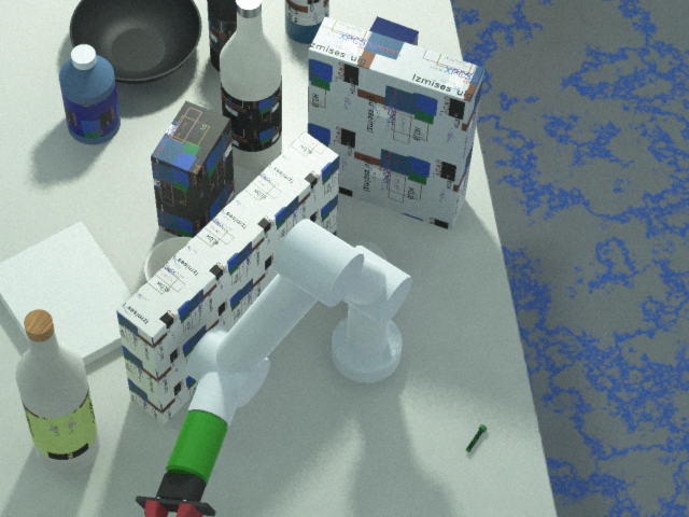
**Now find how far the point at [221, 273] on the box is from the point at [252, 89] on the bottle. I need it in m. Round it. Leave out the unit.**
0.3

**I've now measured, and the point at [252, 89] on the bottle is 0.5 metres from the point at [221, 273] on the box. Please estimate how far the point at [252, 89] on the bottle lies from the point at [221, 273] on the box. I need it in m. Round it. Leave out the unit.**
0.5

